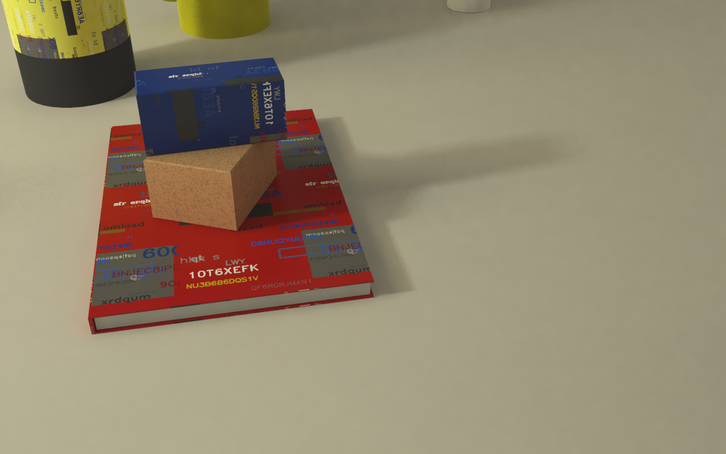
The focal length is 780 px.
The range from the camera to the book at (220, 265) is 42.1 cm.
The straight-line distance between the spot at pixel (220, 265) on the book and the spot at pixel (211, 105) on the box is 8.8 cm.
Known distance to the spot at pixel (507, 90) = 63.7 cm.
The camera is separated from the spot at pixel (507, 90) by 63.7 cm.
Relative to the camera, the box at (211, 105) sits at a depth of 43.3 cm.
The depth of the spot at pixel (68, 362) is 37.6 cm.
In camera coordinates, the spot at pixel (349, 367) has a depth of 37.4 cm.
